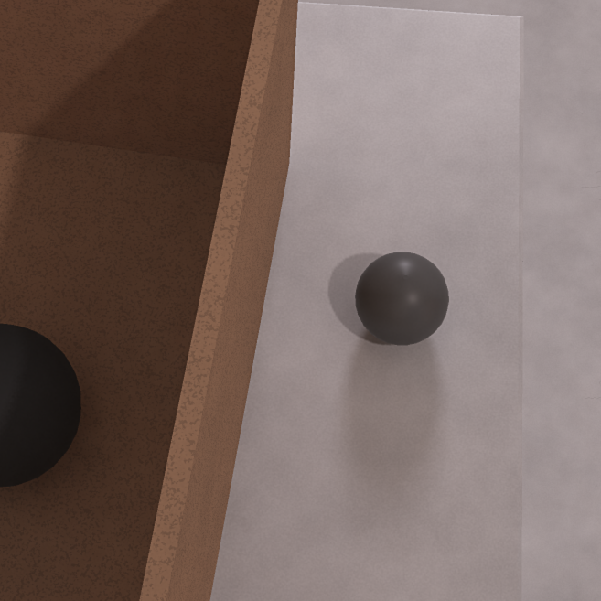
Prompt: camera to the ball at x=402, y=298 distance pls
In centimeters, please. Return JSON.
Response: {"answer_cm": 64.2}

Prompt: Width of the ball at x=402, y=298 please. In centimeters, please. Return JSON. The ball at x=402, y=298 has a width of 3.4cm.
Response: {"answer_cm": 3.4}

